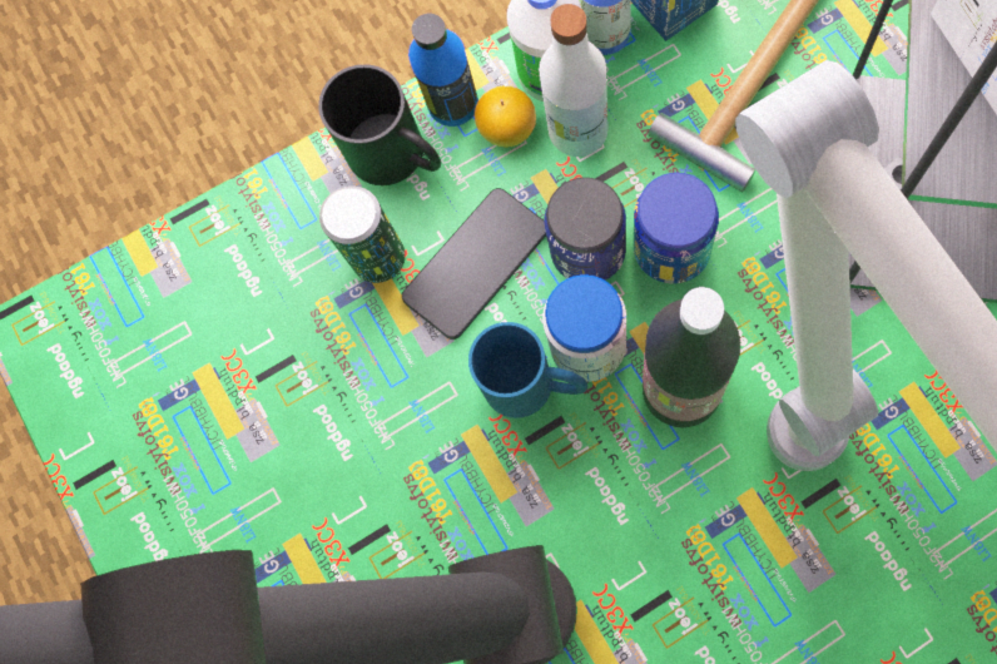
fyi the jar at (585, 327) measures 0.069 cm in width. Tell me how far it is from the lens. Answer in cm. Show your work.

0.069 cm can't be right, so I'll go by the picture.
Physical span ≈ 6.9 cm
Edge pixels: (544, 328), (625, 328)
Span in the image = 625 - 544 = 81 px
Focal length ≈ 1200 px
Depth = focal length * physical span / span in the image = 1200 * 6.9 / 81 = 102.2 cm
